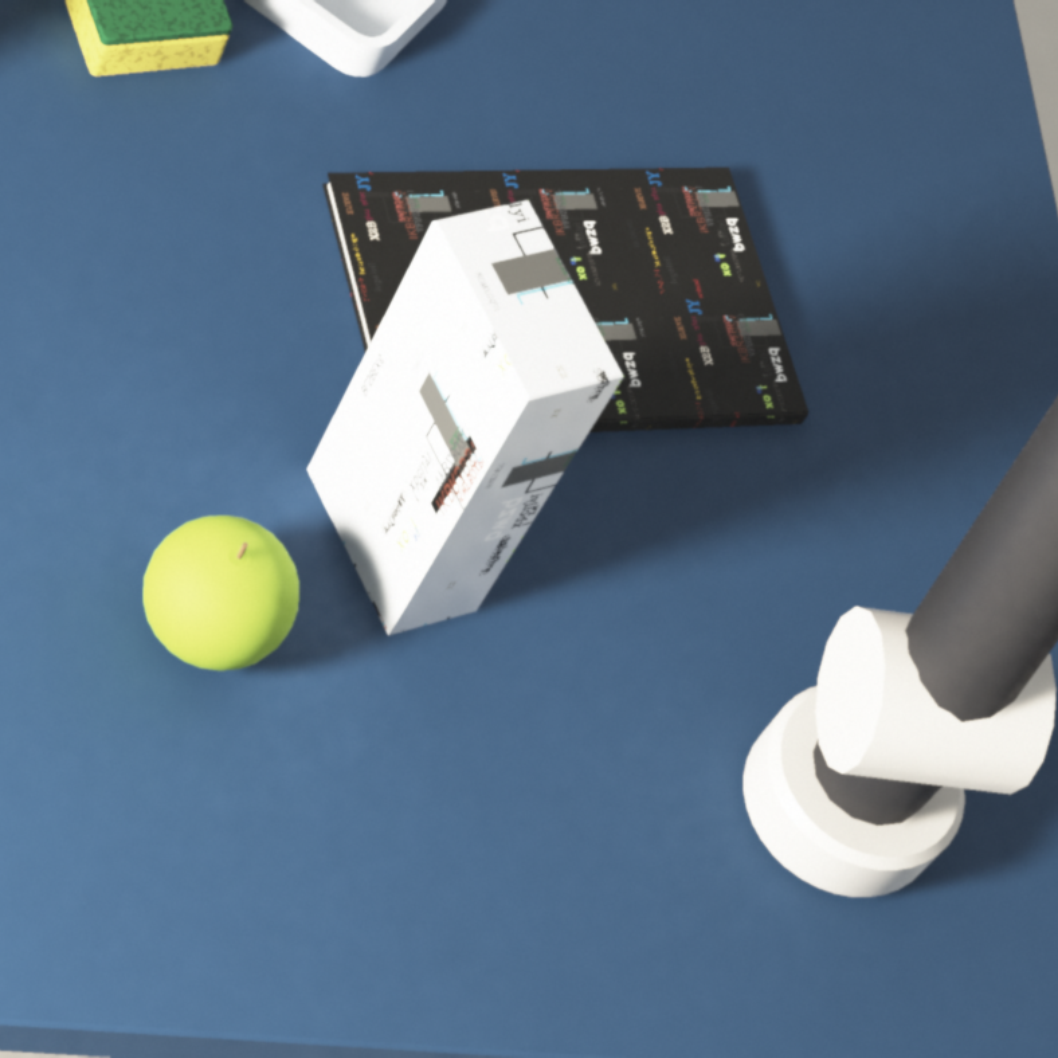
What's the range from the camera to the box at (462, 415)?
132 cm
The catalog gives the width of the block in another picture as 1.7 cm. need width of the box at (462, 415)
10 cm
